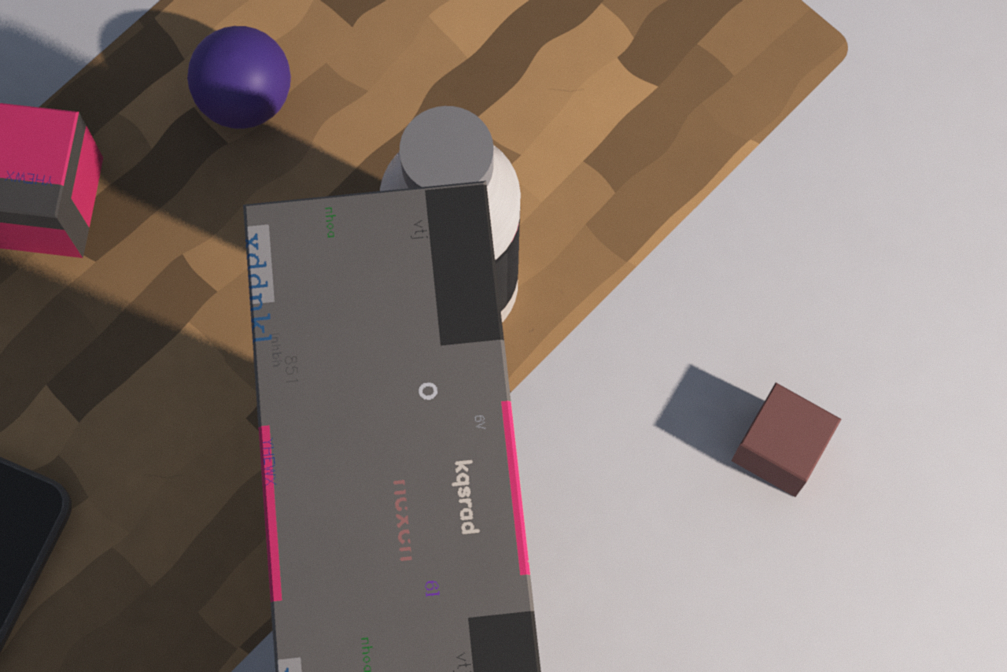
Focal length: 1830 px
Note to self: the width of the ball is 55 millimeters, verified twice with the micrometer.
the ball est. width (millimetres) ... 55
